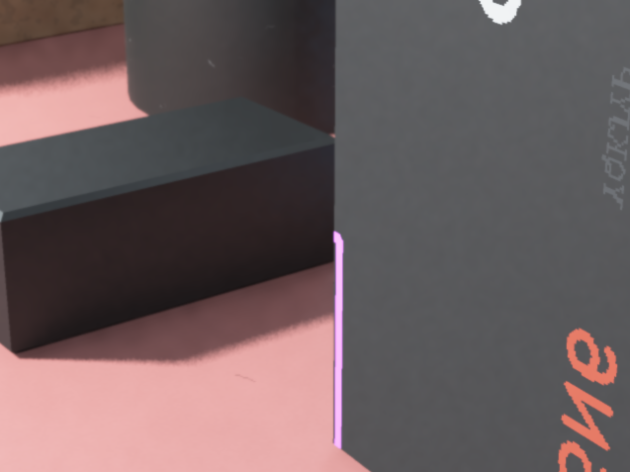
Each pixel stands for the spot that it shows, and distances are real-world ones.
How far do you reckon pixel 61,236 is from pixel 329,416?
Going straight from pixel 61,236 to pixel 329,416 covers 5.4 centimeters.
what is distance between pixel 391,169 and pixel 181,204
A straight line from pixel 391,169 to pixel 181,204 would be 7.4 centimeters long.
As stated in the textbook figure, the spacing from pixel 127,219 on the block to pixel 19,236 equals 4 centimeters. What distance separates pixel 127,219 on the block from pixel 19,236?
A string stretched from pixel 127,219 on the block to pixel 19,236 would measure 4 centimeters.
